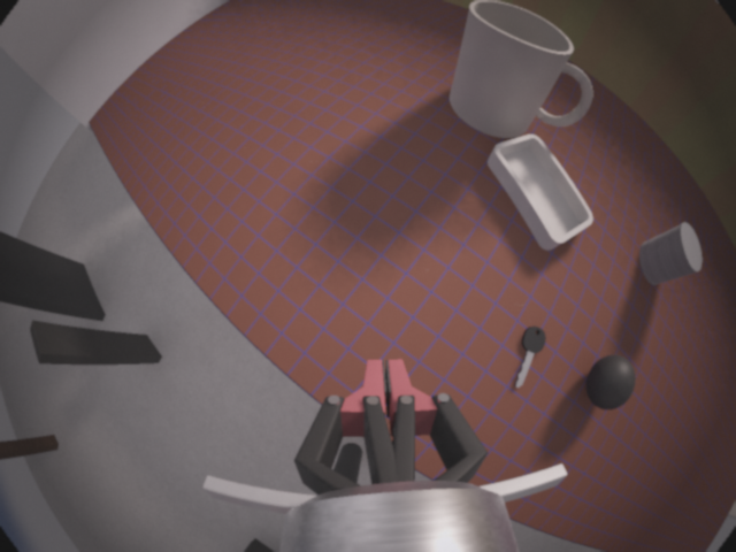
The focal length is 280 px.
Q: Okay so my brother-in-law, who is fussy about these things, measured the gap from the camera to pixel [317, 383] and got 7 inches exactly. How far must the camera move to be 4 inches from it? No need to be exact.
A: 3 inches
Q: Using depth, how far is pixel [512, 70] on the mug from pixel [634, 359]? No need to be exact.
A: 11 inches
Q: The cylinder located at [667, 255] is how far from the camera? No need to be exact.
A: 6 inches
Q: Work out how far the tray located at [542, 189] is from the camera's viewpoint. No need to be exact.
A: 8 inches
